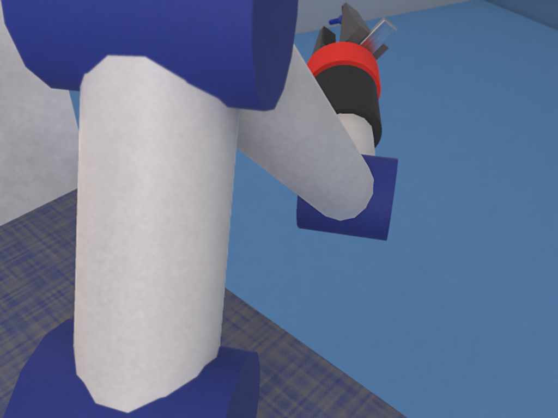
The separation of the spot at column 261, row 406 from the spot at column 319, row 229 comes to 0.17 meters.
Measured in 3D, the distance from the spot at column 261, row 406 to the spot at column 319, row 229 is 0.17 meters.
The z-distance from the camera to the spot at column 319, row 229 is 0.542 meters.
